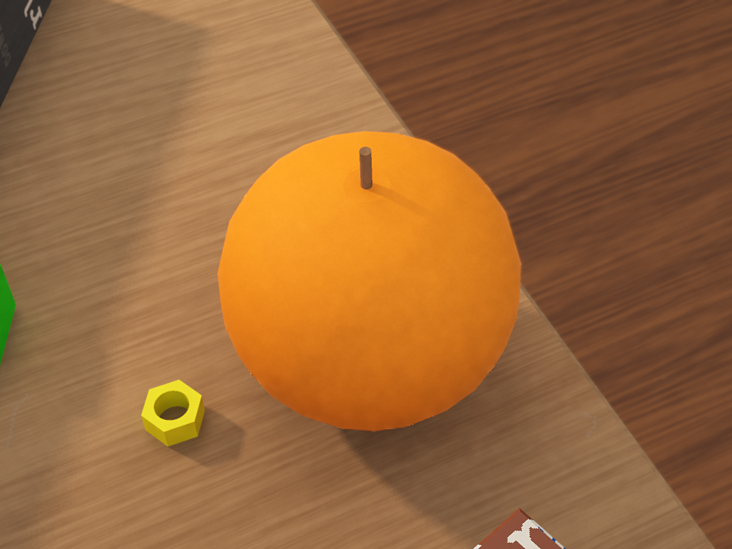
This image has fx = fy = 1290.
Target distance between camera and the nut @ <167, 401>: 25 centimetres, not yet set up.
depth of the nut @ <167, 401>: 31 centimetres
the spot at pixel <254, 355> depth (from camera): 27.8 centimetres
